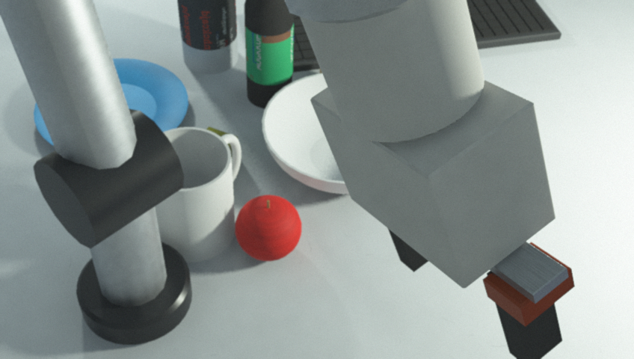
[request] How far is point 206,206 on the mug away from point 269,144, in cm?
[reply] 13.7 cm
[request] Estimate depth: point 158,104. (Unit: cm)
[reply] 98.4 cm
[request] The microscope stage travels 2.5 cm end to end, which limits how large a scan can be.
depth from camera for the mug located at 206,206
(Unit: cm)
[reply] 76.1 cm
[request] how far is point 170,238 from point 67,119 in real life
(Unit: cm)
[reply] 24.4 cm
